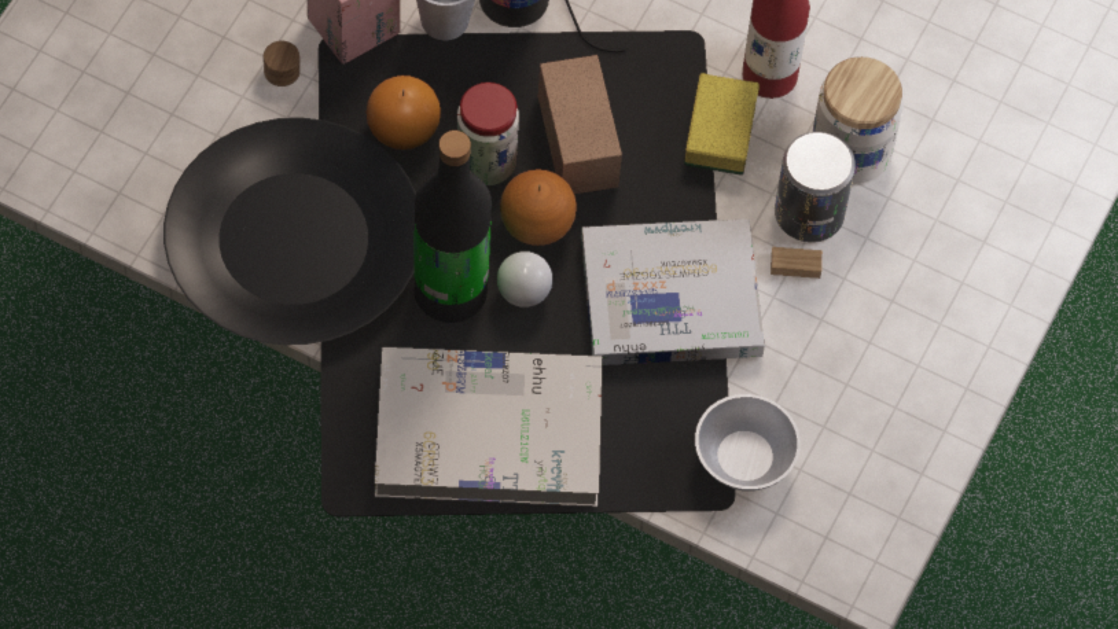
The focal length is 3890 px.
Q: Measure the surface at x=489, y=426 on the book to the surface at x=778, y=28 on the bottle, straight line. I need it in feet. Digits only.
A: 1.7
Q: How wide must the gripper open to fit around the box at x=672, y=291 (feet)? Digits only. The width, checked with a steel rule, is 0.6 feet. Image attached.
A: 0.6
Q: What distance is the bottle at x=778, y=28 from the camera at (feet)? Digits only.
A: 13.8
